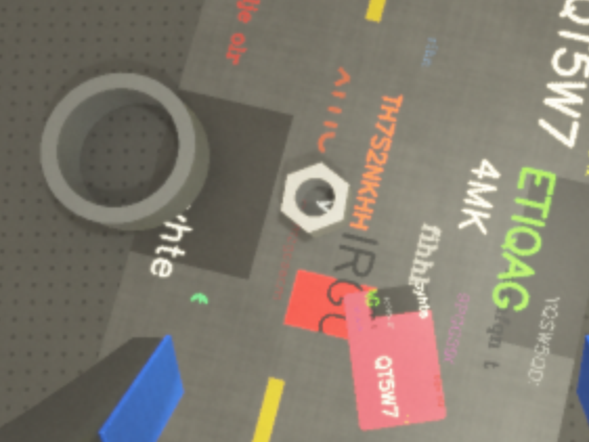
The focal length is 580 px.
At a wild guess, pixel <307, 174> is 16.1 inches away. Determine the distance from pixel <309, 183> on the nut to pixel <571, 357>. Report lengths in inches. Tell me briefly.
About 7.8 inches, straight-line.

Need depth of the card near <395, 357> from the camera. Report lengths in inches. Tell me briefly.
It's roughly 14 inches from the lens.

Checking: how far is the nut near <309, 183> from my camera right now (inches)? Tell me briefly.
Estimated at 14.9 inches.

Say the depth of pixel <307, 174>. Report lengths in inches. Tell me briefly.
Its depth is about 14.6 inches.

